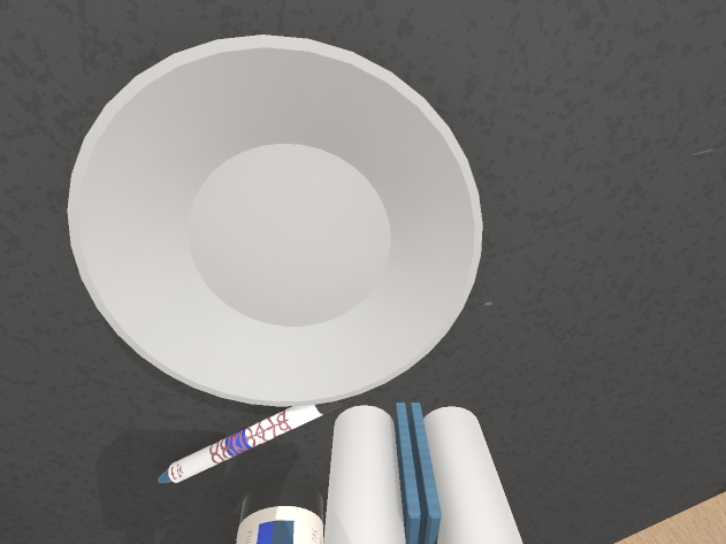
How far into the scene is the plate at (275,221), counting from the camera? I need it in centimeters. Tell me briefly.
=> Around 14.6 cm.
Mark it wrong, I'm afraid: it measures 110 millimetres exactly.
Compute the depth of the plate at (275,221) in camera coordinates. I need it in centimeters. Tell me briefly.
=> It's 11 cm, as stated.
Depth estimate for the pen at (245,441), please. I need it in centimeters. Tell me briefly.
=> 14.7 cm.
